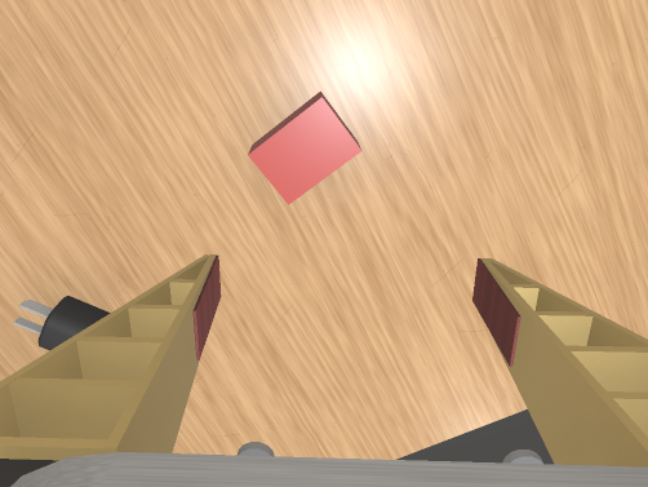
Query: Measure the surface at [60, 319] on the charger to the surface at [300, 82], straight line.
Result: Roughly 19.2 cm.
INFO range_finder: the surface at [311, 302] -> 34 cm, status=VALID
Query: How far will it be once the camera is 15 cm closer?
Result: 19 cm.
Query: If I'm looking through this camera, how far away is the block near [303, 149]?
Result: Roughly 27.6 cm.
